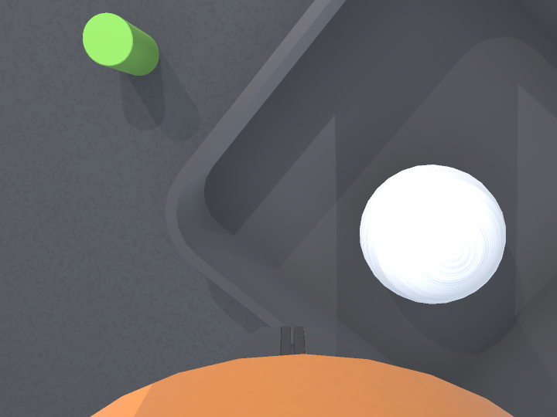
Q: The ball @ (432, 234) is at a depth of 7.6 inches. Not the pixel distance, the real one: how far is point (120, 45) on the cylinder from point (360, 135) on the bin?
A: 5 inches
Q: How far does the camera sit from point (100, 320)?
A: 10.9 inches
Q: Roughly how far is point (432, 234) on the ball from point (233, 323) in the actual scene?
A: 5.3 inches
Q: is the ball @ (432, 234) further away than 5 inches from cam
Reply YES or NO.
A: YES
